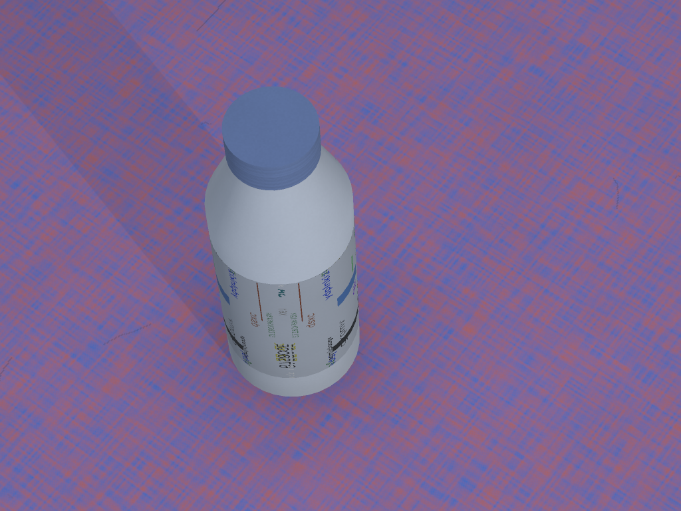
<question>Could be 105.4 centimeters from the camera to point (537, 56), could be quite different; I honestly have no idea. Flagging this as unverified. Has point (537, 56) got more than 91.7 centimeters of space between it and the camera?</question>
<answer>No.</answer>
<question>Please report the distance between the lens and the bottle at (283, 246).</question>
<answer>60.7 centimeters.</answer>
